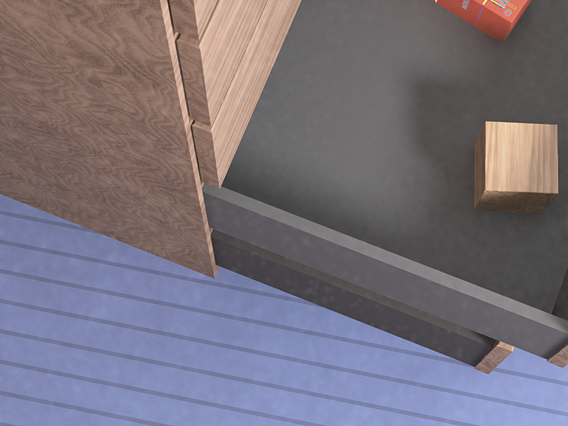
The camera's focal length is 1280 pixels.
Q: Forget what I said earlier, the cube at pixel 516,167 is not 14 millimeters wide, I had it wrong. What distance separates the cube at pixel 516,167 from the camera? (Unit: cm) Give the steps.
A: Real size: about 6.2 cm
Endpoints: (474, 165), (557, 169)
Size in the image = sqrt((557 - 474)^2 + (169 - 165)^2) = 83 px
Depth = focal length * real size / size in the image = 1280 * 6.2 / 83 = 95.6 cm
